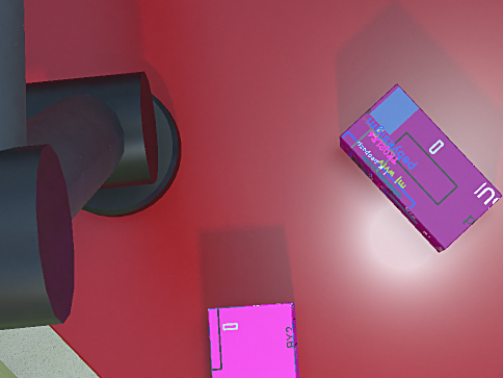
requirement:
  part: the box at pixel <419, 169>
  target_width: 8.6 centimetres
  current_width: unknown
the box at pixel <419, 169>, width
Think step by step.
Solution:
Depth ≈ 113.9 cm
Opposite edges: (388, 197), (448, 140)
Size in pixels = √((448 - 388)² + (197 - 140)²) = 83 px
Focal length ≈ 1410 px
Physical size = depth × size in pixels / focal length = 113.9 × 83 / 1410 = 6.7 cm
